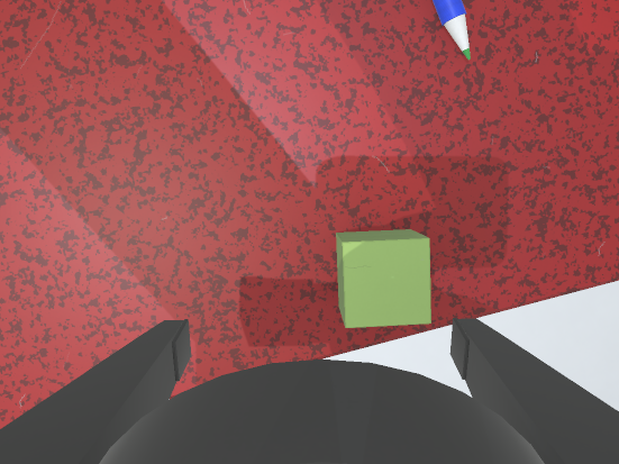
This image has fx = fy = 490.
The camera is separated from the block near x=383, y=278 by 17cm.
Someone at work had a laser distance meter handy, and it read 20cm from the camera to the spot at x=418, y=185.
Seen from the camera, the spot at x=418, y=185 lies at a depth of 20cm.
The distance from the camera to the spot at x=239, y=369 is 21cm.
